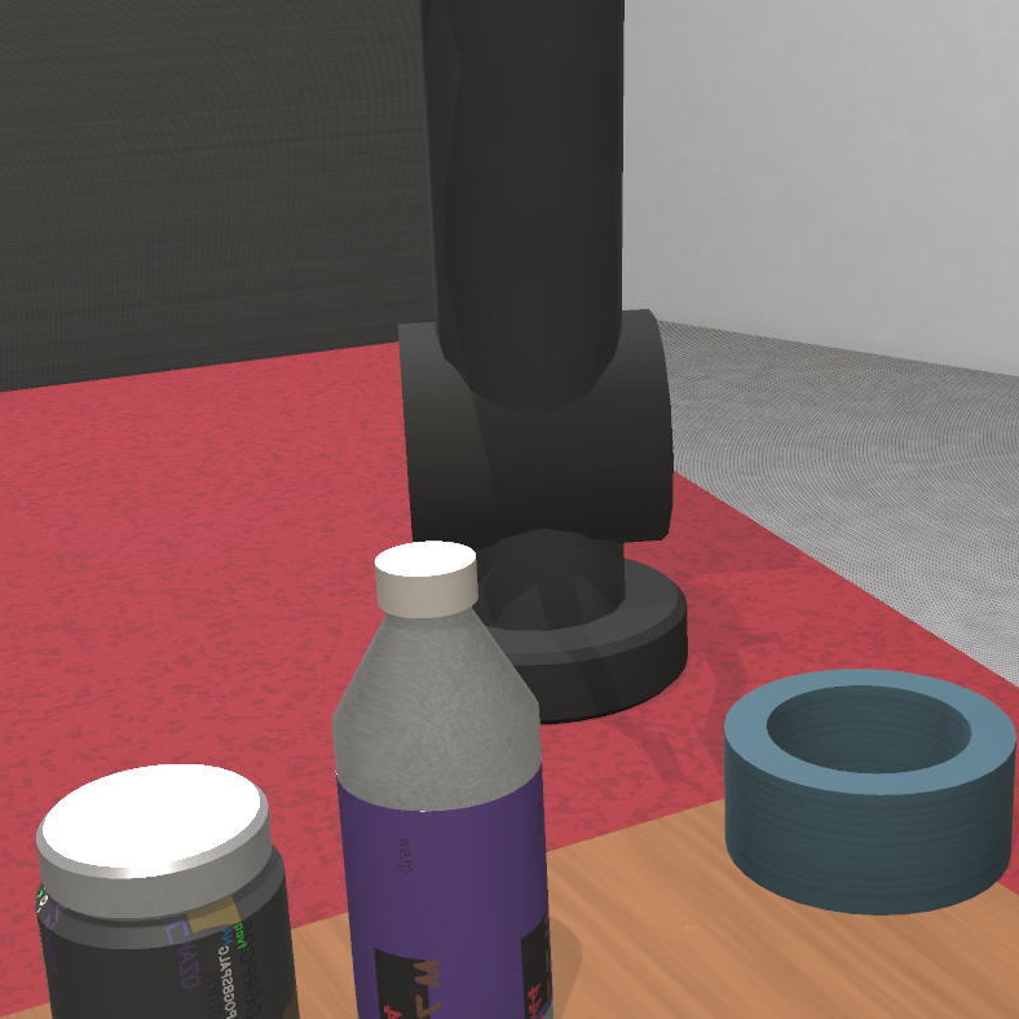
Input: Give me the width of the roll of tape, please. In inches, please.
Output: 4.1
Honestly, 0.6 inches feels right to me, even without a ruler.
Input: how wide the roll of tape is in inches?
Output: 4.1
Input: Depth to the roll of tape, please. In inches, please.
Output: 24.6
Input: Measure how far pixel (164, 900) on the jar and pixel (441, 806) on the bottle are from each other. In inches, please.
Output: 4.2
